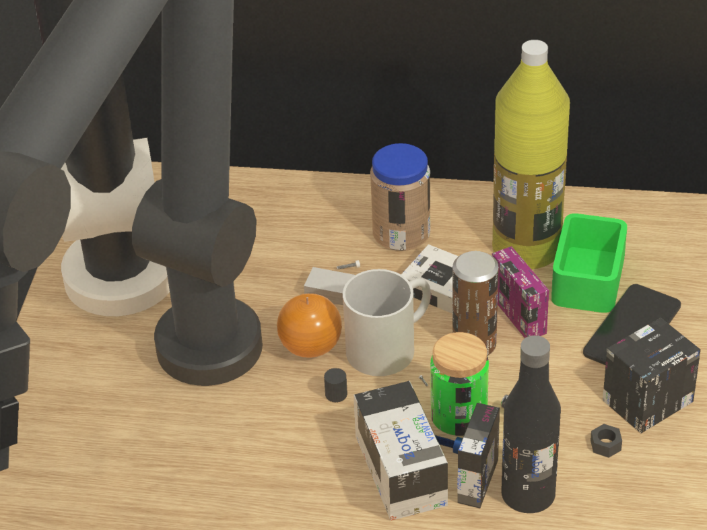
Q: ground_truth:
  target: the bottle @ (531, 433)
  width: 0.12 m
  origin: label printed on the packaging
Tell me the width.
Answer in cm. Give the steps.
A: Actual span ≈ 12.0 cm (as stated)
No estimate is needed, so the answer is 12.0 cm.
